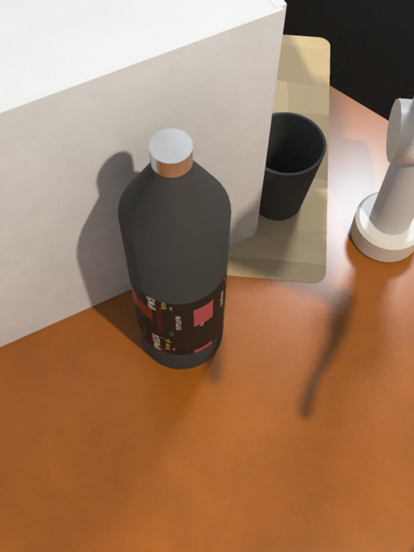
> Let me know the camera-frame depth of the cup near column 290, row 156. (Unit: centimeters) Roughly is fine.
roughly 81 centimeters
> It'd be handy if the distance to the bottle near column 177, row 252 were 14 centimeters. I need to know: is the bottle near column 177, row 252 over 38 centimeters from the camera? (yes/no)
yes
